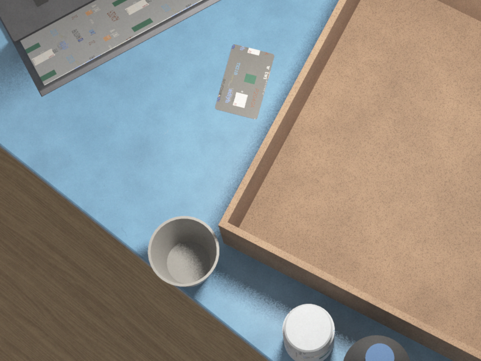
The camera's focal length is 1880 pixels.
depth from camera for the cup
around 2.28 meters
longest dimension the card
around 0.08 meters
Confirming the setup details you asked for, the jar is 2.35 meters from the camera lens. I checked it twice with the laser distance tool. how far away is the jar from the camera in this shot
2.35 meters
